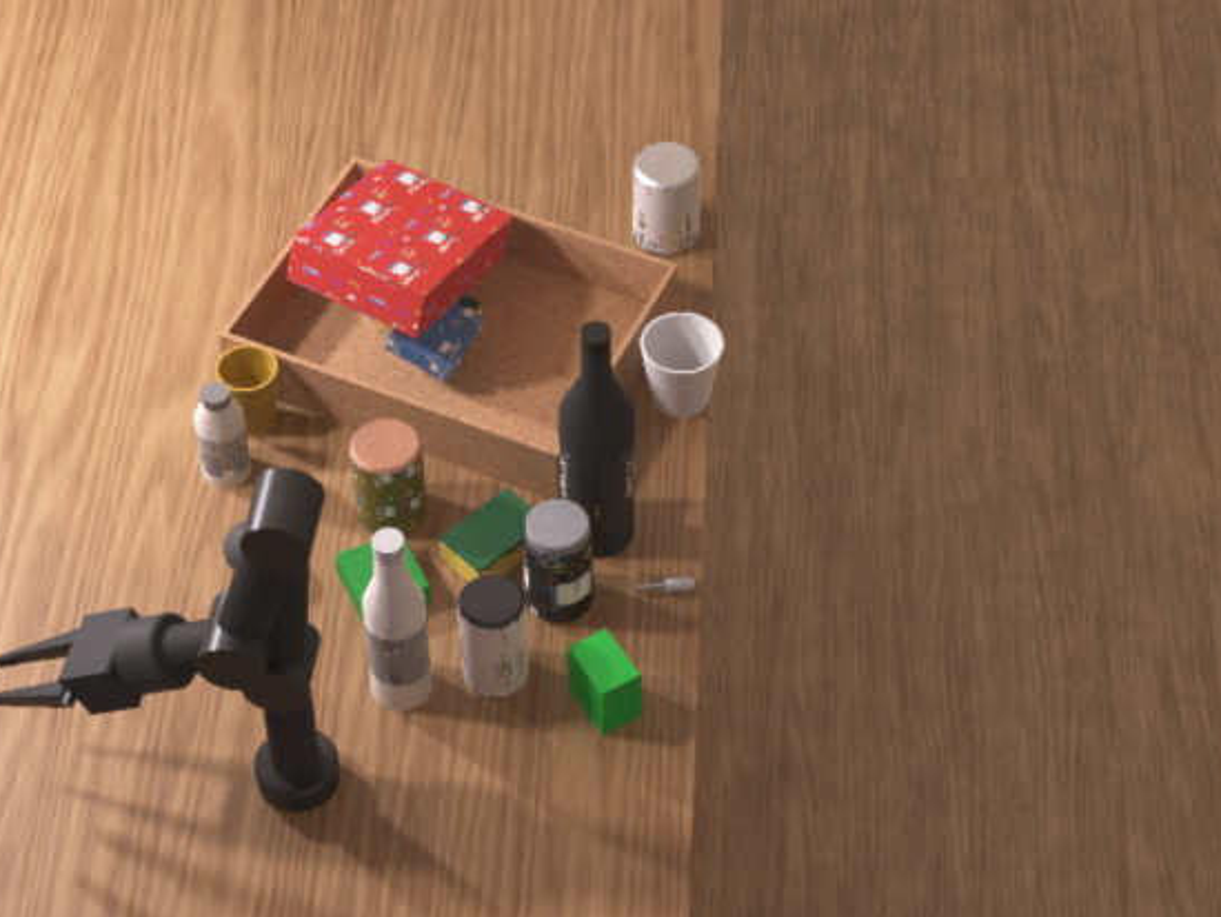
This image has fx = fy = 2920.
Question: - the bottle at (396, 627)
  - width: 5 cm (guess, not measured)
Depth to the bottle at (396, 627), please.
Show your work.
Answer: Physical size ≈ 5.9 cm
Edges: (364, 622), (426, 616)
Apparent size = sqrt((426 - 364)^2 + (622 - 616)^2) = 62 px
Depth = focal length * physical size / apparent size = 2920 * 5.9 / 62 = 277.9 cm
